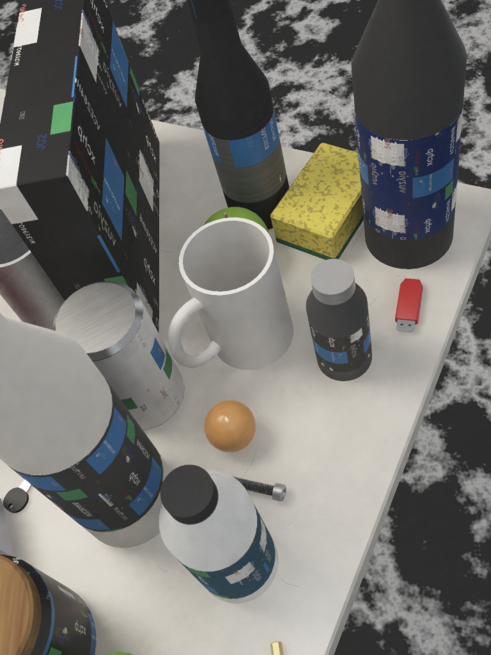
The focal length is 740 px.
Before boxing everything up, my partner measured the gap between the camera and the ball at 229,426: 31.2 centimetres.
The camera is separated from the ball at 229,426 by 31.2 centimetres.
